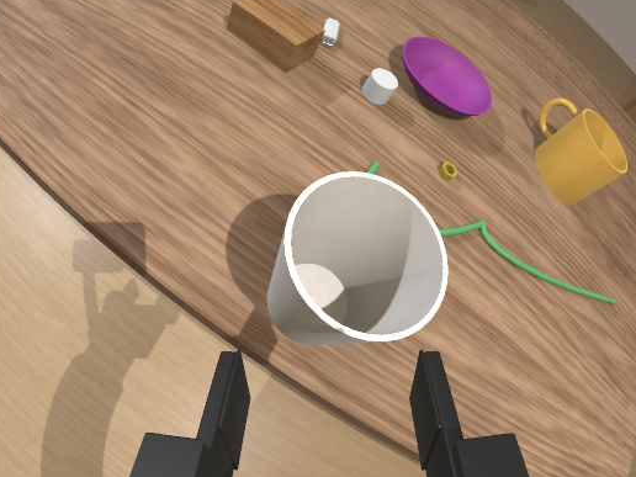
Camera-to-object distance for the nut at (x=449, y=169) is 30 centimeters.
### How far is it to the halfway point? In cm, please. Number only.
15

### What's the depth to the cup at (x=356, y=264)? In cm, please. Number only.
21.2

